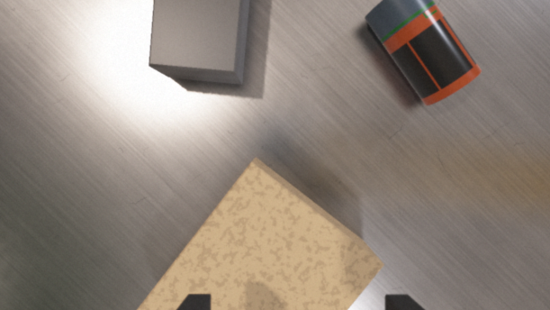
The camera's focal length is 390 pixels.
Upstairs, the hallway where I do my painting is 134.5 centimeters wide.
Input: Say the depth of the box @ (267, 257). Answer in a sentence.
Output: It's about 19.2 centimeters away.
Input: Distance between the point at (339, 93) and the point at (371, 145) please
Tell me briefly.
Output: Estimated: 3.7 centimeters.
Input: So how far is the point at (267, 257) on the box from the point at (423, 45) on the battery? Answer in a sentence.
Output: I get 13.4 centimeters.
